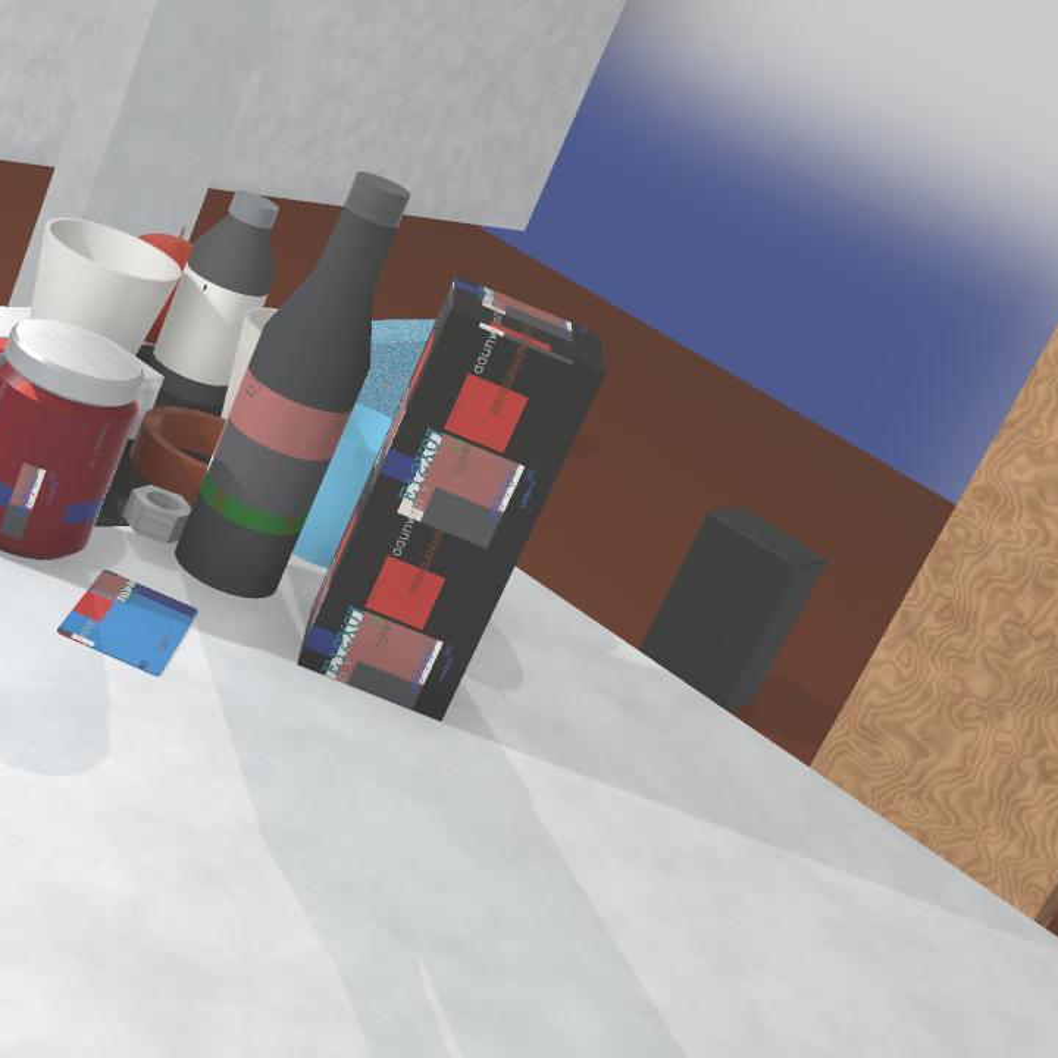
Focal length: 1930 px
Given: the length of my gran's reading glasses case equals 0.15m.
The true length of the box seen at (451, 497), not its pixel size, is 0.21m.
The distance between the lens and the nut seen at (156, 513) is 1.06m.
